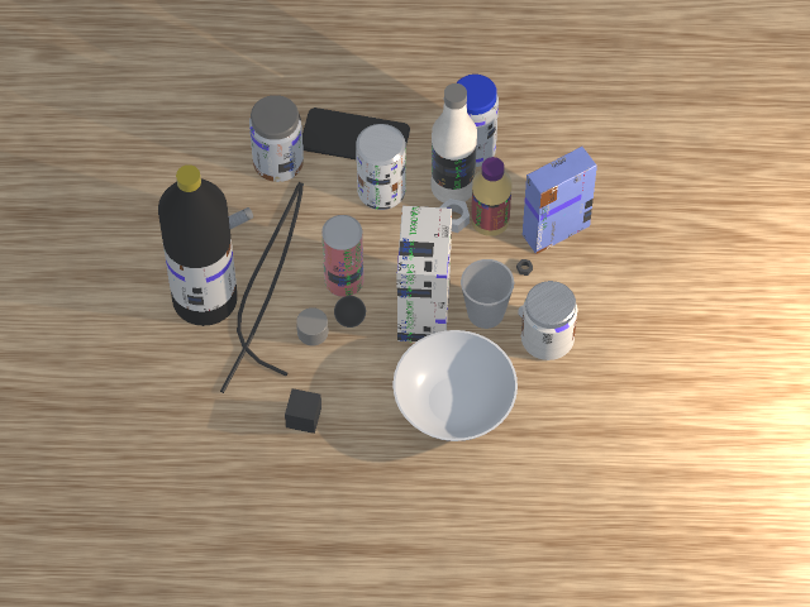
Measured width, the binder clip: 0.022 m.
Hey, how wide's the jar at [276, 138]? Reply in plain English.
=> Probably around 0.07 m.
